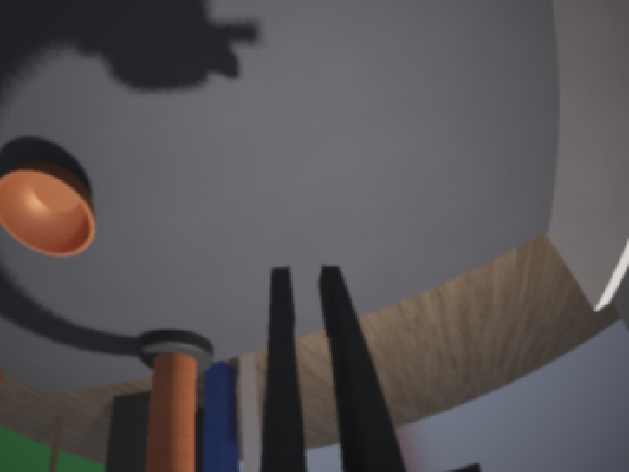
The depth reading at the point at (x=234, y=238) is 29 centimetres.
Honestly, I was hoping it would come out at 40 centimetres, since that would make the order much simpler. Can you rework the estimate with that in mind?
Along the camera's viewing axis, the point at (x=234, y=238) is 29 centimetres out.
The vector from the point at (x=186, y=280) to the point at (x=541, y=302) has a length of 243 centimetres.
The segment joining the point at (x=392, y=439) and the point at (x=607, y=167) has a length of 27 centimetres.
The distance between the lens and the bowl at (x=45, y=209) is 23 centimetres.
